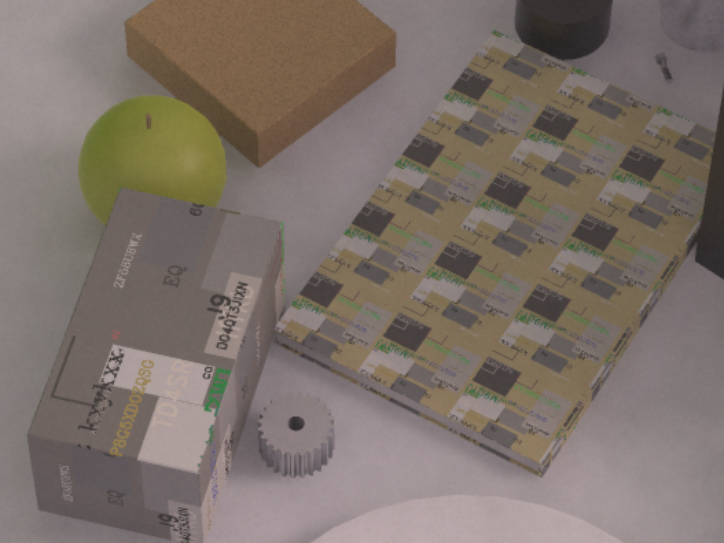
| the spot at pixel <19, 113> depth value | 1.74 m |
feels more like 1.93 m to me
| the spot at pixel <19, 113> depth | 1.74 m |
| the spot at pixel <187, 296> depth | 1.58 m |
